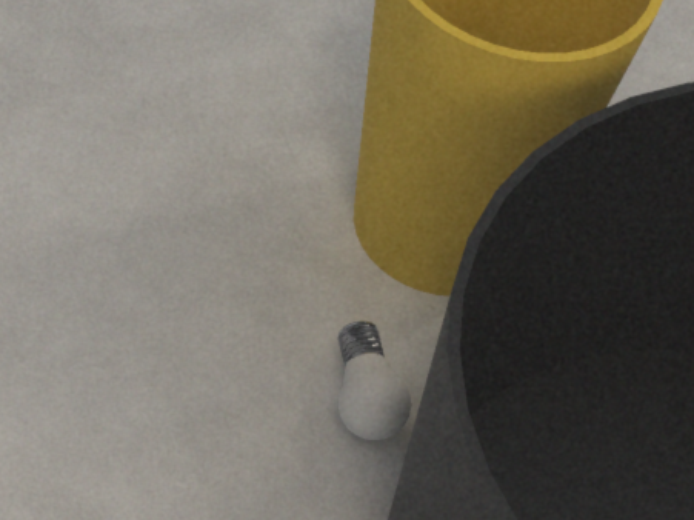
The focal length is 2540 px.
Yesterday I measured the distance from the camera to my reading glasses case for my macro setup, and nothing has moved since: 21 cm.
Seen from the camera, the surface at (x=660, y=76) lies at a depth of 82.1 cm.
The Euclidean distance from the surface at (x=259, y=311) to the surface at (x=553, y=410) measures 8.9 cm.
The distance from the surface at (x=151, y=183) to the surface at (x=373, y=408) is 10.9 cm.
